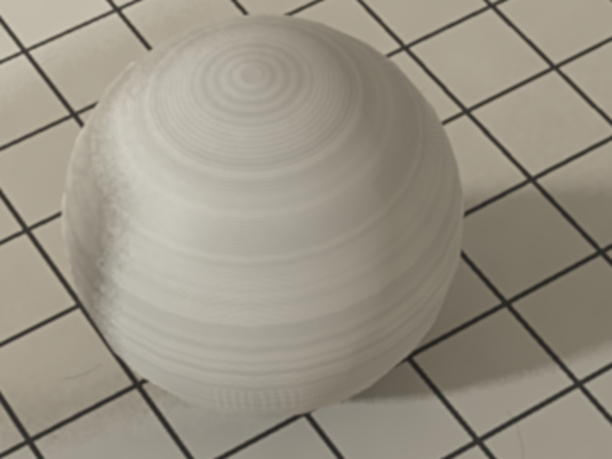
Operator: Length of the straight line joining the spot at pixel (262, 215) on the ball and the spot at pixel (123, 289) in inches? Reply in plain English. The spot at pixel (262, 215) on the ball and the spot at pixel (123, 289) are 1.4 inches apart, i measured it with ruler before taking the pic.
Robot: The direct distance between the spot at pixel (262, 215) on the ball and the spot at pixel (123, 289) works out to 1.4 inches.
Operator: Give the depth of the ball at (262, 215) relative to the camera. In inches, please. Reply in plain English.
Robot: The camera is separated from the ball at (262, 215) by 16.1 inches.
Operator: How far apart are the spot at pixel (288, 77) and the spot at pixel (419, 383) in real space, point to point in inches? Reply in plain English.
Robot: From the spot at pixel (288, 77) to the spot at pixel (419, 383) it is 3.7 inches.
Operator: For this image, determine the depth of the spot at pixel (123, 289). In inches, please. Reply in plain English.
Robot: Relative to the camera, the spot at pixel (123, 289) sits at a depth of 16.7 inches.
